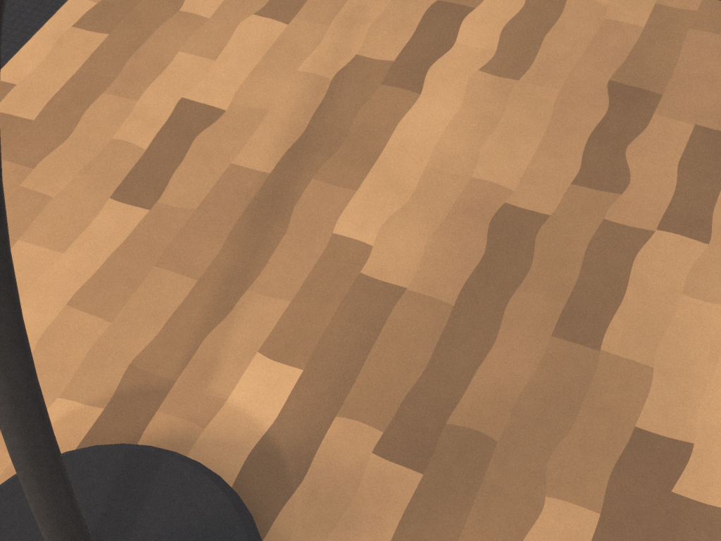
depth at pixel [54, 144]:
66 centimetres
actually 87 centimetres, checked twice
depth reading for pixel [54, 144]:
87 centimetres
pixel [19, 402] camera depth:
48 centimetres
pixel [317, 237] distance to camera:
79 centimetres
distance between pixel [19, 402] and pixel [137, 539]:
17 centimetres
